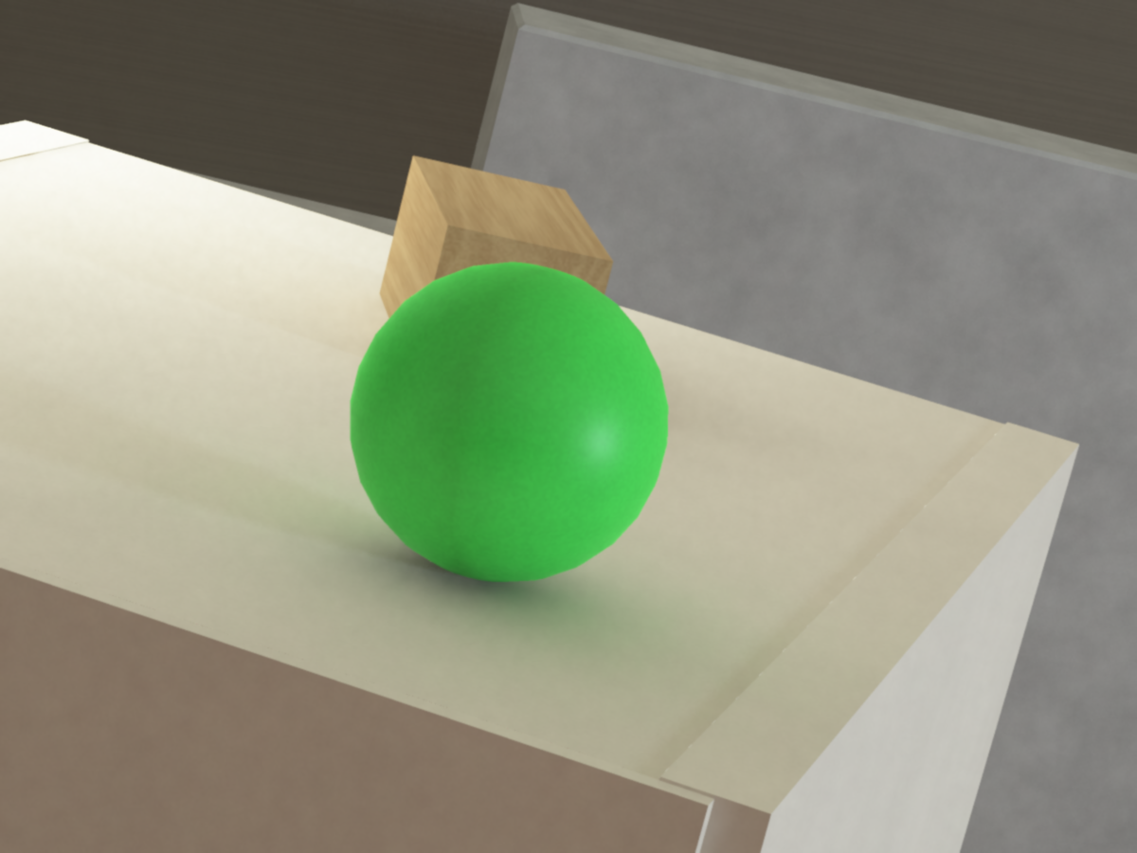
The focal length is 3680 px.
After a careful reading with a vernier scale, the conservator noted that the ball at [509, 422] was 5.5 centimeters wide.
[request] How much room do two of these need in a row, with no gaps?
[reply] It works out to 11 centimeters.
